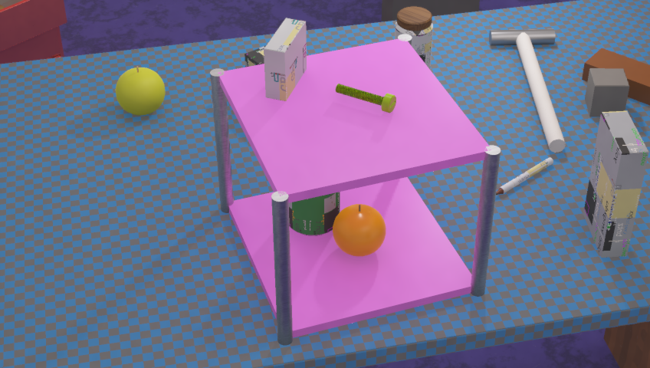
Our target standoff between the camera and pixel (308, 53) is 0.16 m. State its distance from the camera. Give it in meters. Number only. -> 1.96
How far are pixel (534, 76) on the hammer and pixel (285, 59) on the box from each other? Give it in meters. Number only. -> 0.6
